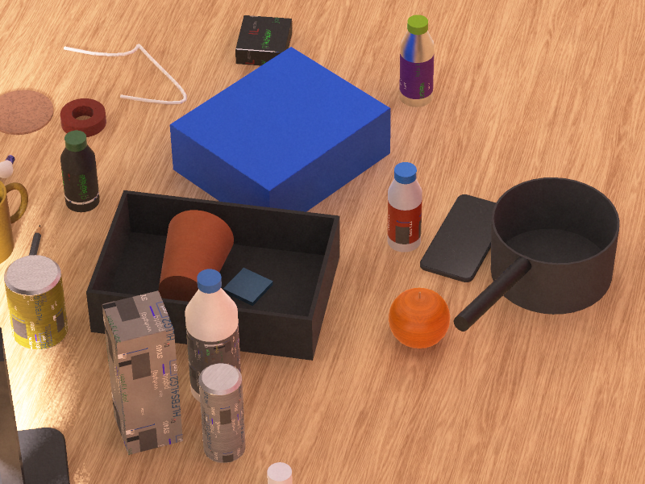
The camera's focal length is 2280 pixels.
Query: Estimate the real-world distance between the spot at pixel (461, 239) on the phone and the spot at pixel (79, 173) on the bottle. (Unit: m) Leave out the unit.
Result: 0.53
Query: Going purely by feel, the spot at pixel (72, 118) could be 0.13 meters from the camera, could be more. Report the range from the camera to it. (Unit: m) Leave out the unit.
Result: 3.31
